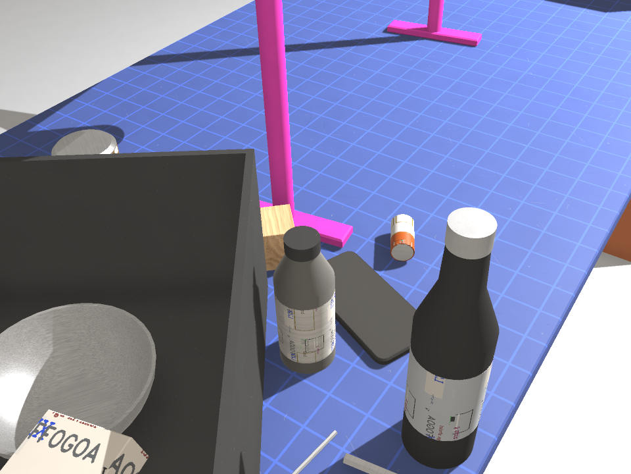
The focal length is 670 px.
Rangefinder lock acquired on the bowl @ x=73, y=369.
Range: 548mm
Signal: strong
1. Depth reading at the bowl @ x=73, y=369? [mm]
548mm
